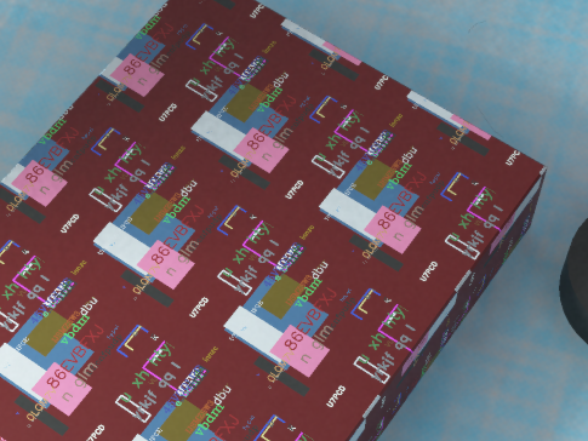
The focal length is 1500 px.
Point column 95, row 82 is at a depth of 0.515 m.
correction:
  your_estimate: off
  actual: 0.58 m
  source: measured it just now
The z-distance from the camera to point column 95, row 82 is 0.58 m.
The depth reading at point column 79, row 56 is 0.645 m.
